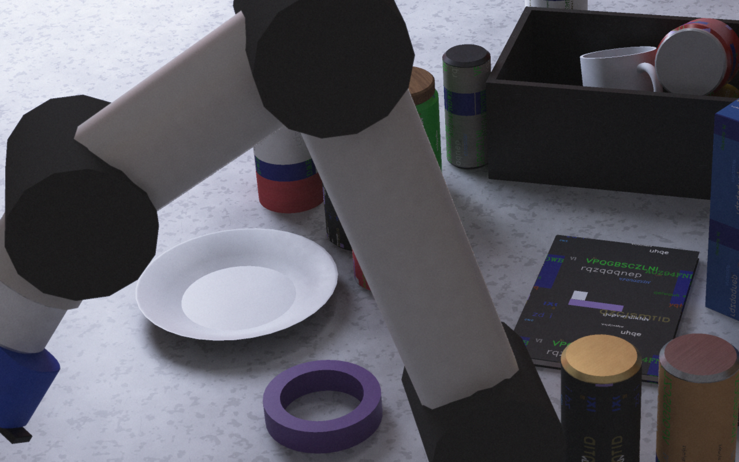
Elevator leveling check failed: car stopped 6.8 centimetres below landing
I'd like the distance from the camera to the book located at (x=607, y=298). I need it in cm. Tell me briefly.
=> 164.7 cm, roughly.
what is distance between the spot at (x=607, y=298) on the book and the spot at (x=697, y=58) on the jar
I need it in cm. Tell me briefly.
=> approx 31.1 cm
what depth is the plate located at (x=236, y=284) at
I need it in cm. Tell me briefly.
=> Around 172 cm.
